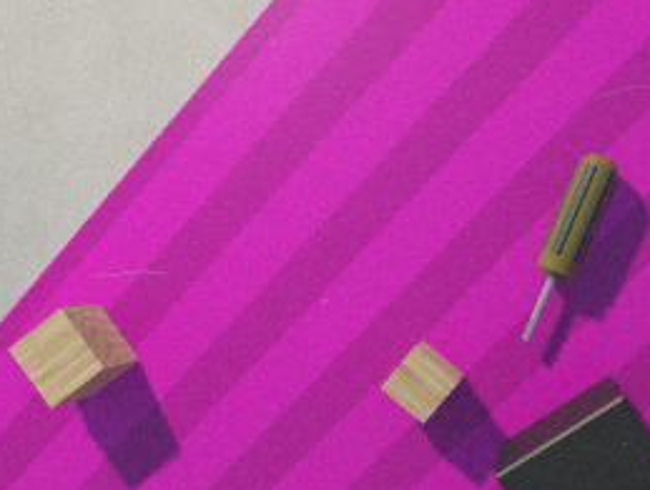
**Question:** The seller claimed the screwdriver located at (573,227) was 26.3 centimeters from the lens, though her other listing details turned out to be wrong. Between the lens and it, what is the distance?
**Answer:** about 34.2 centimeters

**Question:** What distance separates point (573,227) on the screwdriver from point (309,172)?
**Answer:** about 12.5 centimeters

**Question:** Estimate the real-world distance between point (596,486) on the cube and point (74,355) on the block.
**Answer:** about 23.9 centimeters

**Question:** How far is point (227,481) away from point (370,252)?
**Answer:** about 13.5 centimeters

